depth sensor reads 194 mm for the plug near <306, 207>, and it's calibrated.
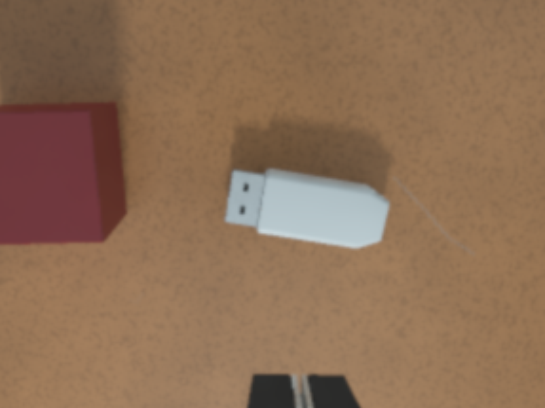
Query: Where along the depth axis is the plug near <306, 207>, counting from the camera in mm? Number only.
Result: 194
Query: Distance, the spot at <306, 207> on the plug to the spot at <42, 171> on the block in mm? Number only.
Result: 76
